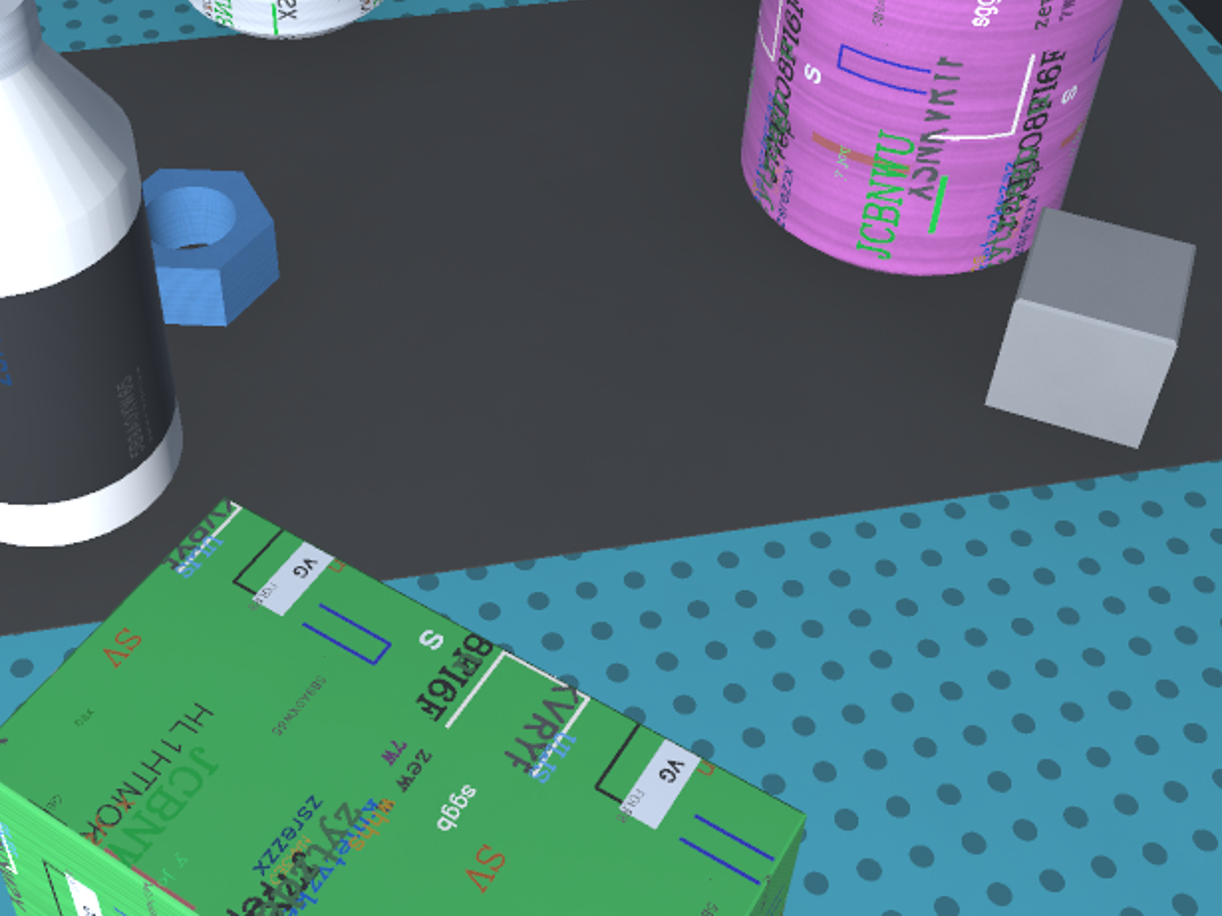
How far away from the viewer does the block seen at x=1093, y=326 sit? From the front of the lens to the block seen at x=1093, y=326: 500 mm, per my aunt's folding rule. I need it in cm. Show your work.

Depth = 50.0 cm (from the question)
There's nothing to calculate: the depth is 50.0 cm.
